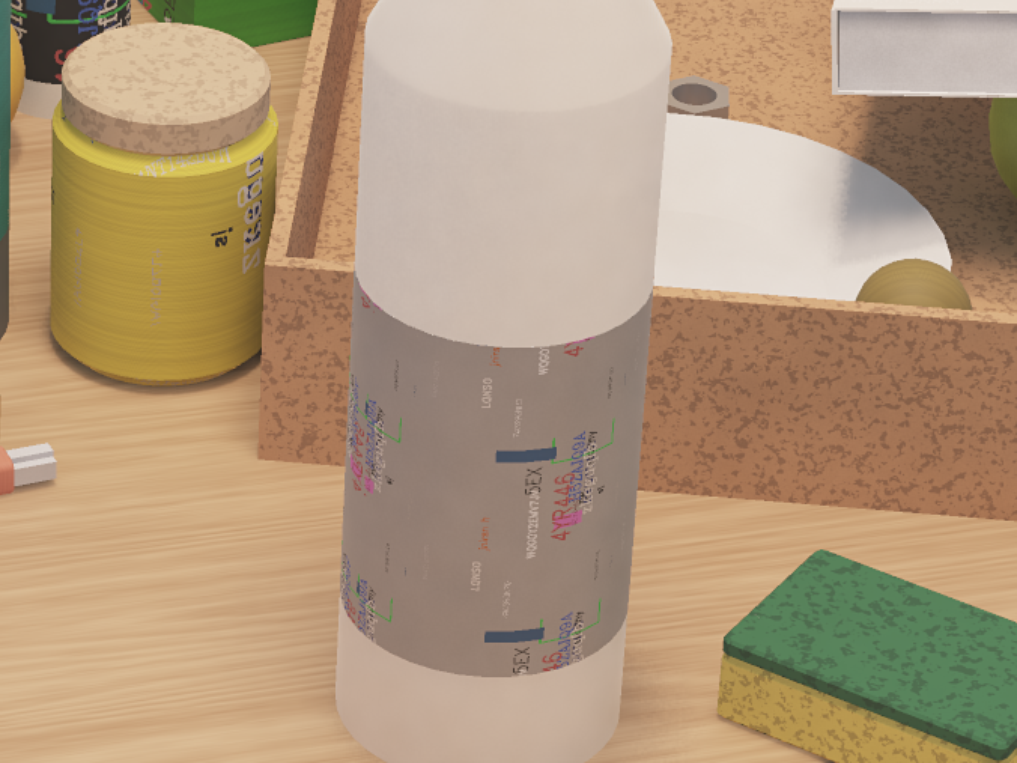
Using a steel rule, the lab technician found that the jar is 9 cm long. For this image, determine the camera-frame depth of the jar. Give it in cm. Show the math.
Actual span ≈ 9.0 cm (from the question)
Edges: (162, 386), (165, 23)
Span in pixels = √((165 − 162)² + (386 − 23)²) = 363 px
Focal length ≈ 5080 px
Depth = focal length × actual span ÷ span in pixels = 5080 × 9.0 ÷ 363 = 126.0 cm
